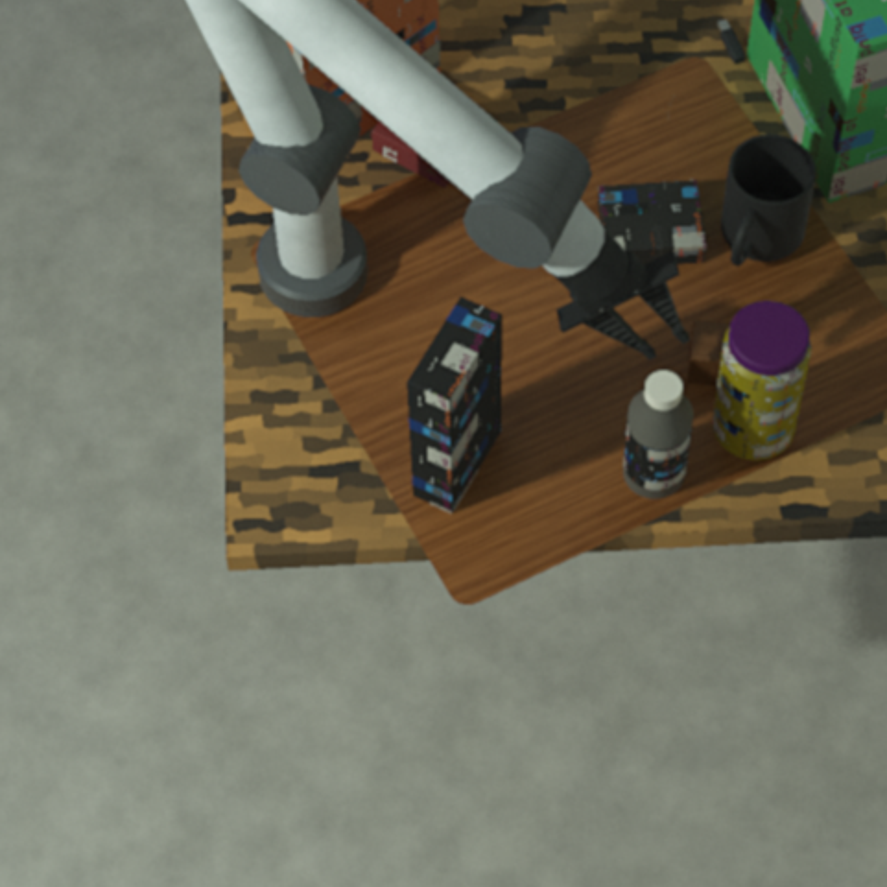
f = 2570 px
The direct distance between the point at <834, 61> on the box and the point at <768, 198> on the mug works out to 0.17 meters.
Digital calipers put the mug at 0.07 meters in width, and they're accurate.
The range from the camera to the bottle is 2.03 meters.
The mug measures 0.07 meters across.
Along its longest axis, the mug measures 0.11 meters.
